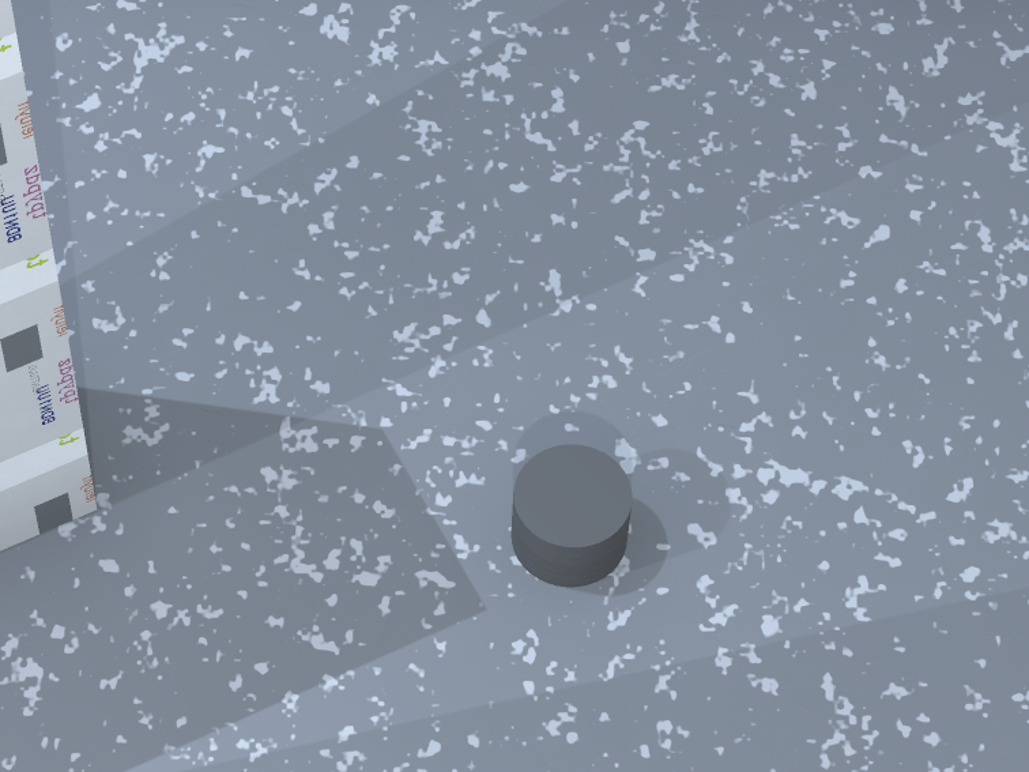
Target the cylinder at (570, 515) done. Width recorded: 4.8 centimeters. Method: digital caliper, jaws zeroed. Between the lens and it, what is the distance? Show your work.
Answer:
Actual size ~ 4.8 cm (given)
Opposite edges: (512, 511), (629, 519)
Size in pixels = sqrt((629 - 512)**2 + (519 - 511)**2) = 117 px
Focal length ~ 3270 px
Depth = focal length * actual size / size in pixels = 3270 * 4.8 / 117 = 134.2 cm
